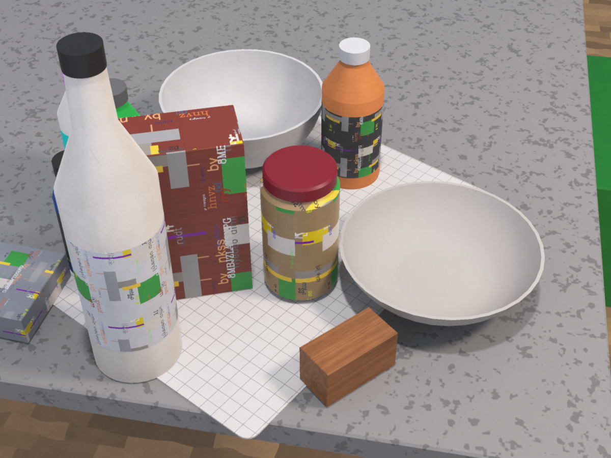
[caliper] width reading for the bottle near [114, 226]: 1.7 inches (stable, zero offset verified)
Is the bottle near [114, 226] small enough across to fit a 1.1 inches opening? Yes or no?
No
